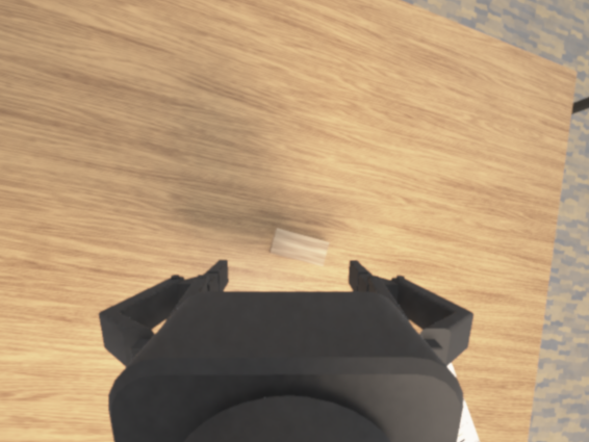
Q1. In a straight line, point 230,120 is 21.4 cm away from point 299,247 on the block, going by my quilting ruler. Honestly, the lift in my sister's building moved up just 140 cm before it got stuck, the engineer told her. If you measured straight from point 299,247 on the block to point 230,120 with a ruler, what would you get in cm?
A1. 21.4

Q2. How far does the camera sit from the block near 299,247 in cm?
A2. 34.8

